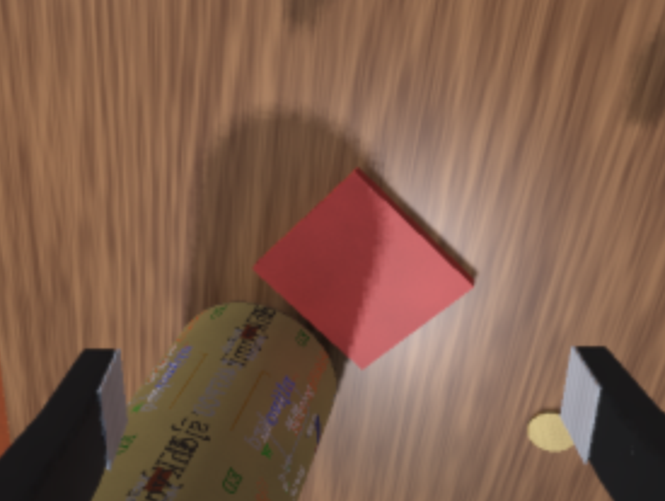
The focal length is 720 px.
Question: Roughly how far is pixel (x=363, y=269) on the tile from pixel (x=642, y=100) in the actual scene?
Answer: 10.4 cm

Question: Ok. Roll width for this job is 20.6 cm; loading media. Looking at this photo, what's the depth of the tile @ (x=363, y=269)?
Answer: 25 cm

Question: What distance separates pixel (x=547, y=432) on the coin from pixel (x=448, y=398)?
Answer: 3.8 cm

